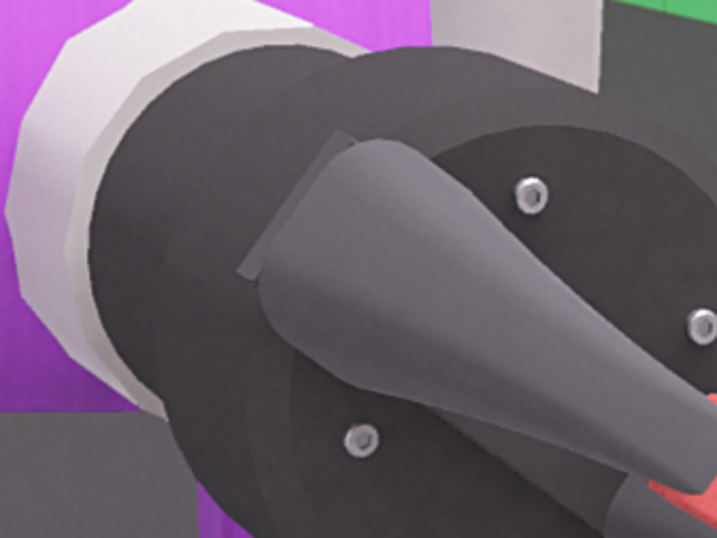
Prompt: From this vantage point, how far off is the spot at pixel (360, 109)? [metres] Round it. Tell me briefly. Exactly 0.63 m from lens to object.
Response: The depth of the spot at pixel (360, 109) is 0.63 m.

